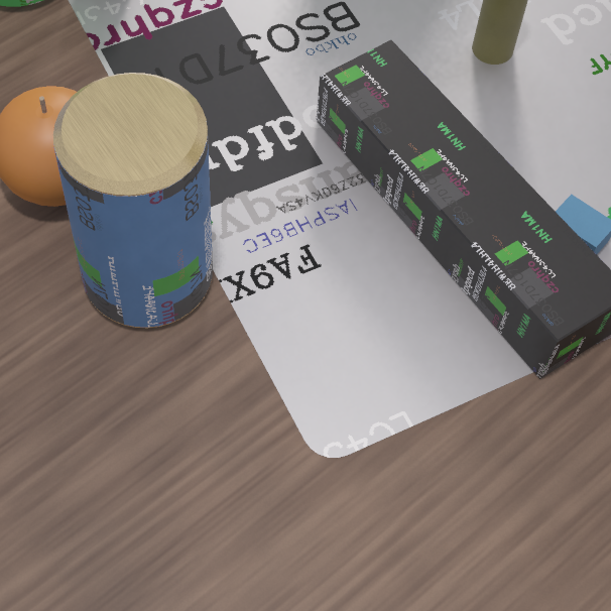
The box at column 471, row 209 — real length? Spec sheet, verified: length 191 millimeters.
The true length of the box at column 471, row 209, not its pixel size, is 191 millimeters.
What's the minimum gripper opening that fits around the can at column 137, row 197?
The true width of the can at column 137, row 197 is 63 millimeters.
